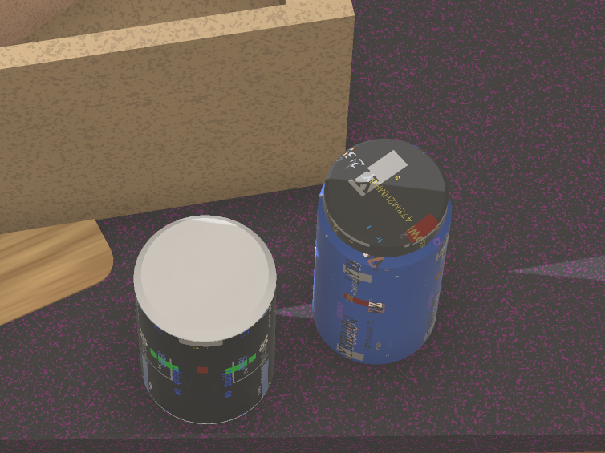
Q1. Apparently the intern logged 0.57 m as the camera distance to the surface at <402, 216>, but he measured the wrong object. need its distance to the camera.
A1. It's 1.21 m away.

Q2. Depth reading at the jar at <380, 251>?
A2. Close to 1.21 m.

